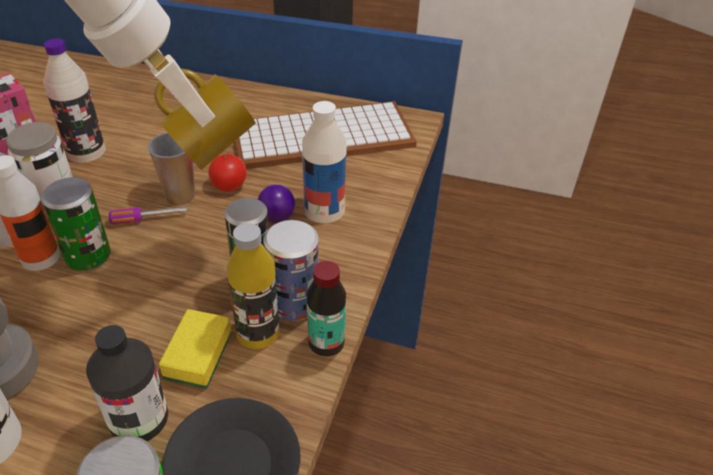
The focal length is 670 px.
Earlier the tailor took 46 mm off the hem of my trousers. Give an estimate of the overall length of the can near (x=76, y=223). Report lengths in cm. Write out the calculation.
Distance from the camera ≈ 91.1 cm
Opposite edges: (61, 179), (91, 269)
Size in pixels = sqrt((91 - 61)^2 + (269 - 179)^2) = 95 px
Real size = distance from the camera * size in pixels / focal length = 91.1 * 95 / 670 = 12.9 cm
